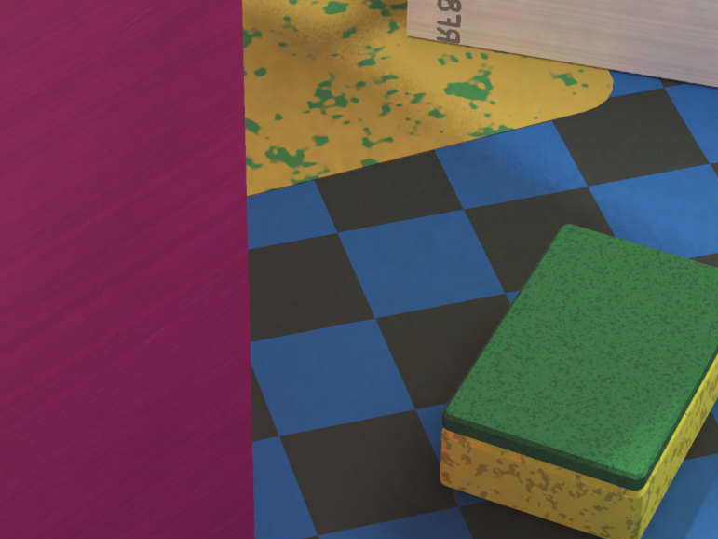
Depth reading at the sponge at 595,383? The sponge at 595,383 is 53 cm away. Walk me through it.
Depth ~ 53.0 cm (as stated)
No estimate is needed, so the answer is 53.0 cm.
